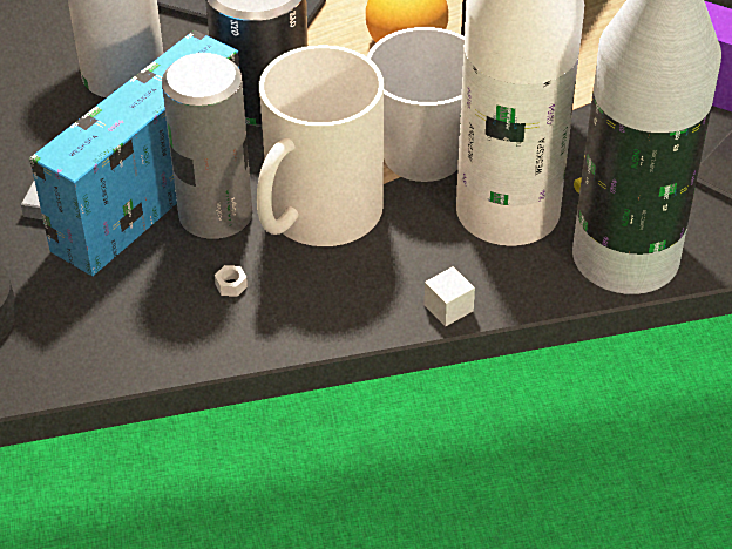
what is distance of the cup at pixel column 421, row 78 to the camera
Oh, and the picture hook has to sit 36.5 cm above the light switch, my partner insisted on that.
116.2 cm
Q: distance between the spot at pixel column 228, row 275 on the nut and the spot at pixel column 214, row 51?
16.4 cm
